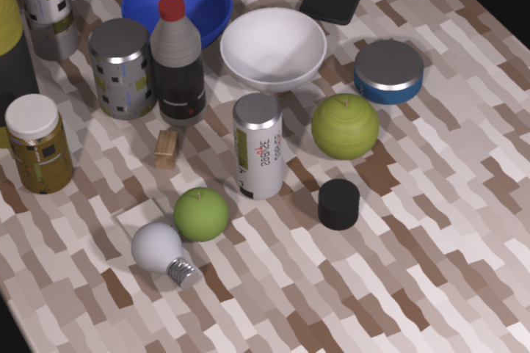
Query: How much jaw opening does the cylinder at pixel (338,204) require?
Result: 4 centimetres
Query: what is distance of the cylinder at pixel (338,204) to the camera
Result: 130 centimetres
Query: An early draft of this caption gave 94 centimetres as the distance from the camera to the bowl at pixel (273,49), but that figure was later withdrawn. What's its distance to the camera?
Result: 150 centimetres
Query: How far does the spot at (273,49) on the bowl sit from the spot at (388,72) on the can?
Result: 16 centimetres
